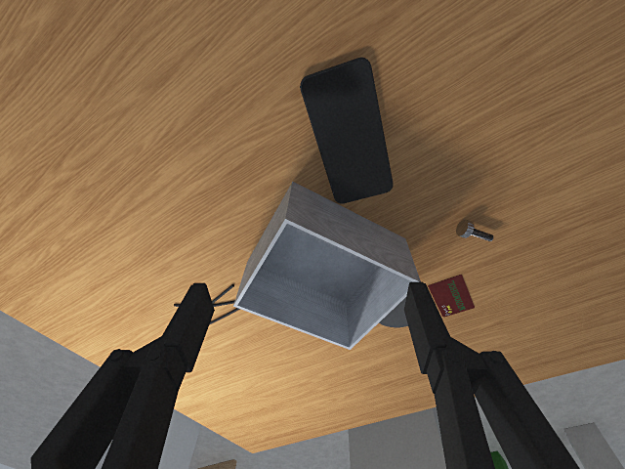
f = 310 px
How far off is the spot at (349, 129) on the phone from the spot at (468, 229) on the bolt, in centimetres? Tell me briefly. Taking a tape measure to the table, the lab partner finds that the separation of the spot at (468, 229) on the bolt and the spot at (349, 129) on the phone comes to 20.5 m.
It looks closer to 20.5 cm, so I'd double-check that 20.5 m.
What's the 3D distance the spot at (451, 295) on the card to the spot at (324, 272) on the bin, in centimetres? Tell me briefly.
It comes to 21.3 cm.
